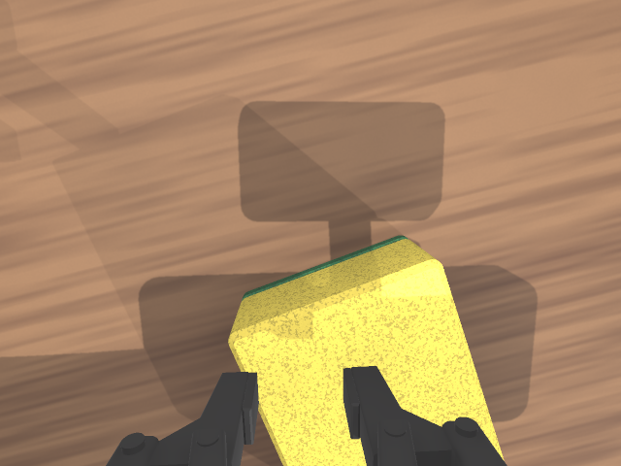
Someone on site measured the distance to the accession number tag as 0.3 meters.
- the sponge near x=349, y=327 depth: 0.12 meters
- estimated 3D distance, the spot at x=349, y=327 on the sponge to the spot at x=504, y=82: 0.11 meters
